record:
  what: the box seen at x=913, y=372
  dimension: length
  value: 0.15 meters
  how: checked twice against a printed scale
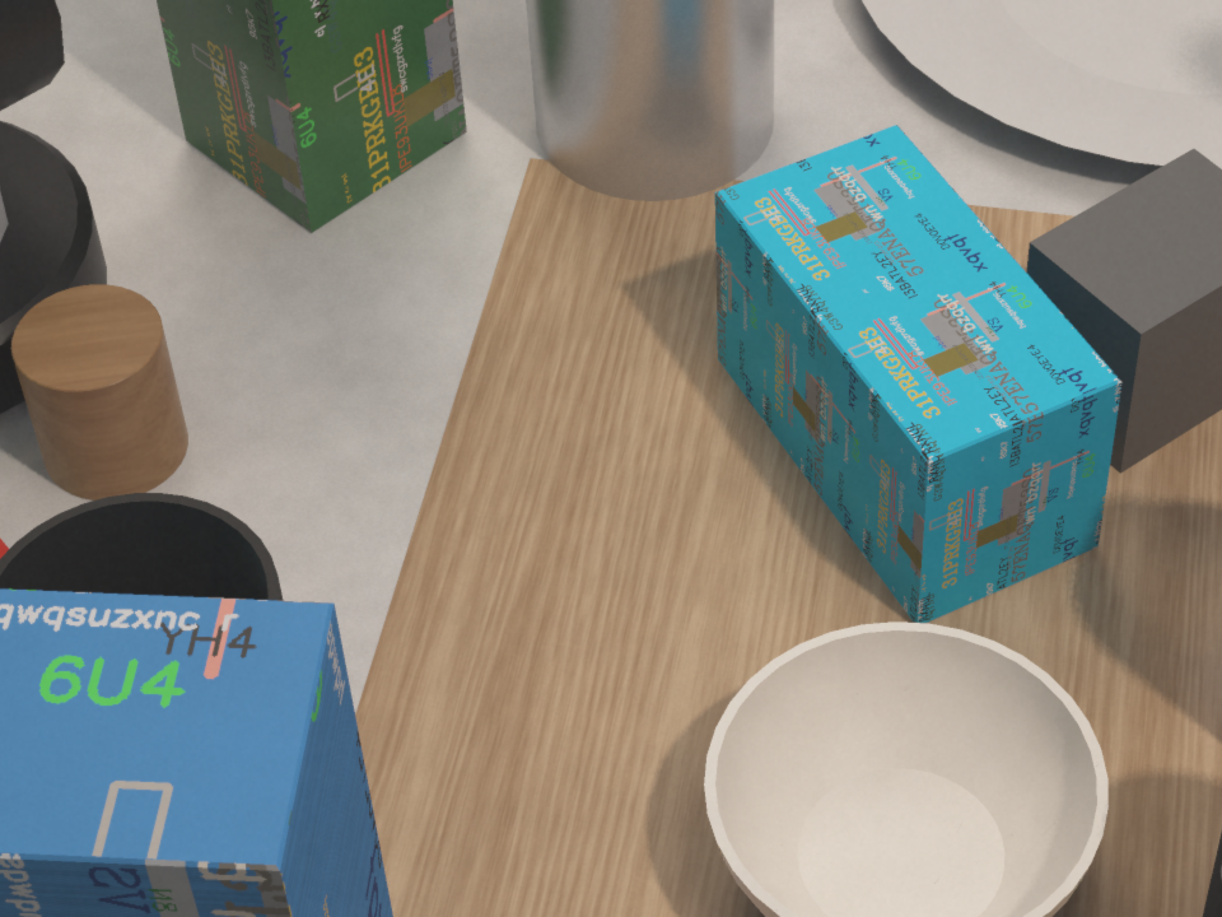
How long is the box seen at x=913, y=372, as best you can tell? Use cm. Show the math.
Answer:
Real span = 15.0 cm (given)
Answer: 15.0 cm
